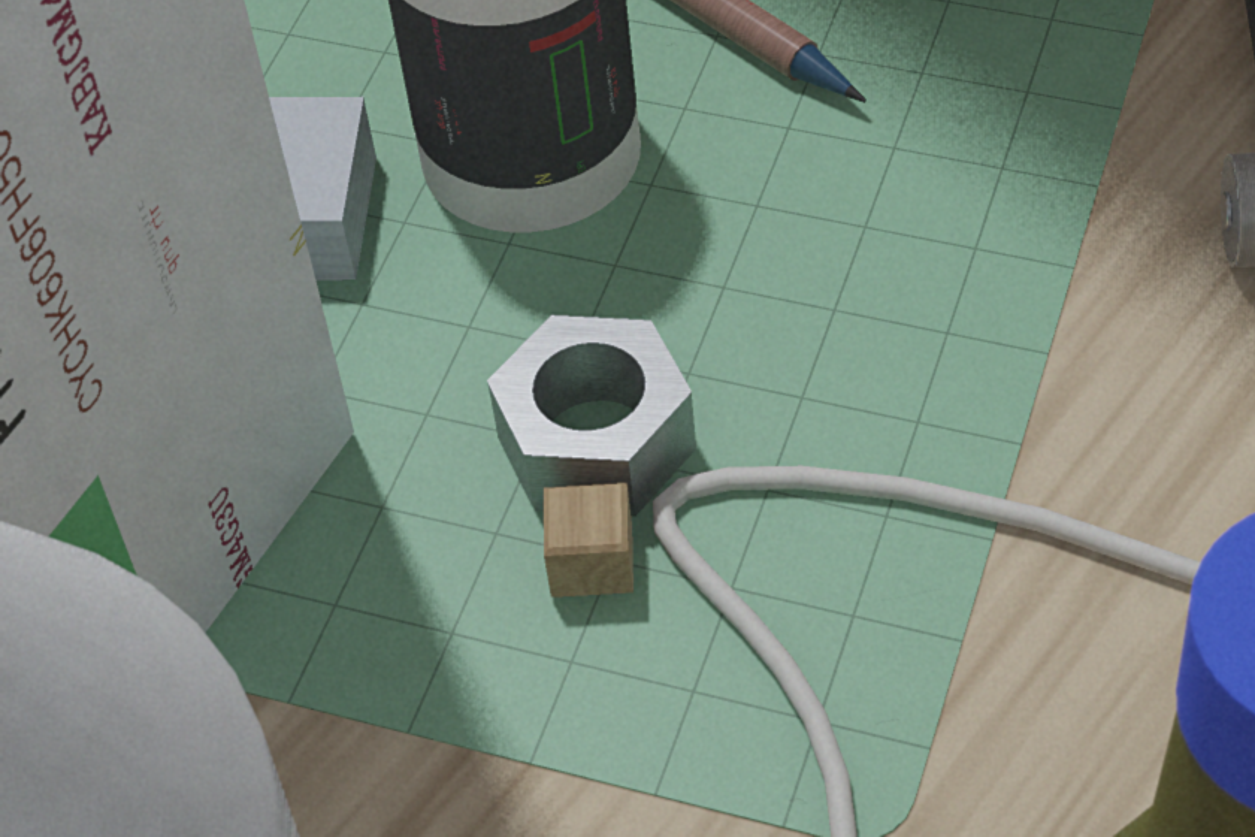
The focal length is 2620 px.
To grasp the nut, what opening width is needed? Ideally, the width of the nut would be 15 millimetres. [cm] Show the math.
Depth ~ 56.2 cm
Edge pixels: (493, 411), (693, 421)
Apparent size = sqrt((693 - 493)**2 + (421 - 411)**2) = 200 px
Actual size = depth * apparent size / focal length = 56.2 * 200 / 2620 = 4.3 cm
